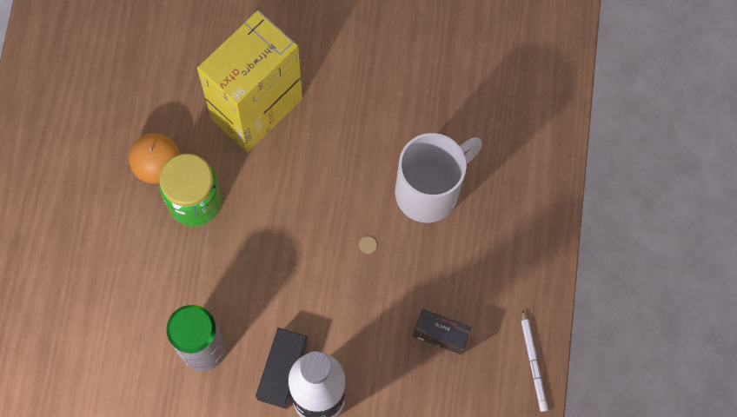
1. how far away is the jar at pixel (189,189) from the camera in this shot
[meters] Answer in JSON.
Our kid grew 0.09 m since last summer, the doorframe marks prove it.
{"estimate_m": 1.53}
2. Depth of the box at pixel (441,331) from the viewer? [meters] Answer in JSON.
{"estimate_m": 1.55}
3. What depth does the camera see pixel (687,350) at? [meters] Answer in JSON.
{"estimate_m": 2.24}
